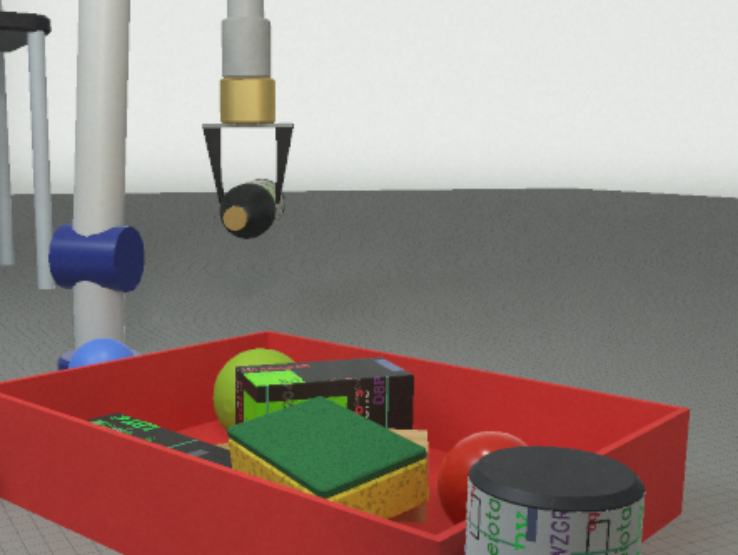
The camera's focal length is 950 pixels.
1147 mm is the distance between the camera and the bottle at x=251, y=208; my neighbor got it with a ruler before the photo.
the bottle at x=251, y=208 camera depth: 1147 mm.
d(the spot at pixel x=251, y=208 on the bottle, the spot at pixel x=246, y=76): 166 mm.
